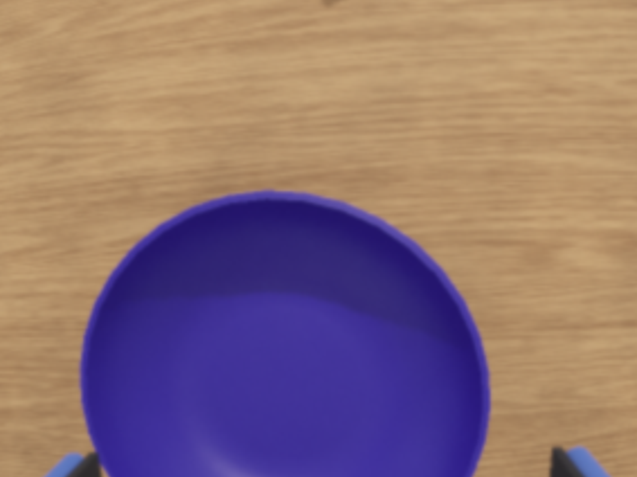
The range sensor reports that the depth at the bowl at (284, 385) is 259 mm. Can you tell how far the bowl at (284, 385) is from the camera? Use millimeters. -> 259 mm
